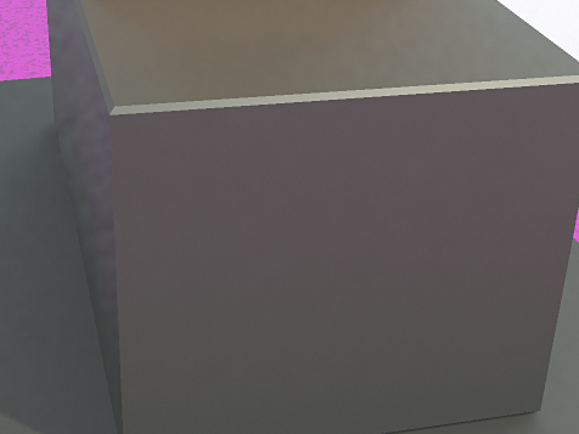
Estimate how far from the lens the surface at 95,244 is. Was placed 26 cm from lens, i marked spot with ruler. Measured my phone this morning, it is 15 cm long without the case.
26 cm

